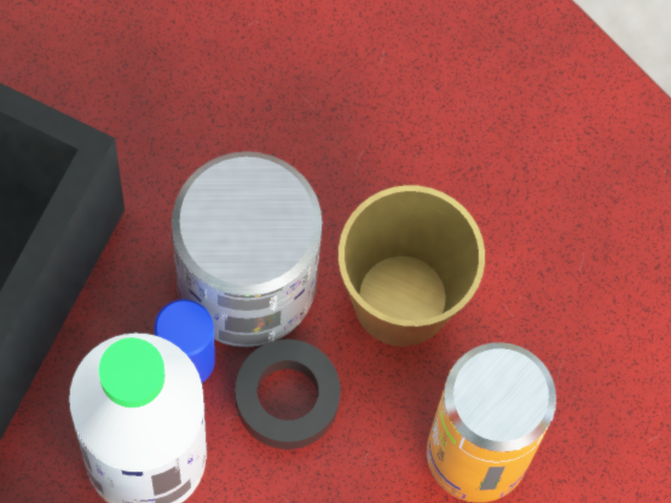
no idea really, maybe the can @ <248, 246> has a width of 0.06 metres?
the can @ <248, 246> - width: 0.07 metres.
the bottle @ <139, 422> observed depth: 1.24 metres.
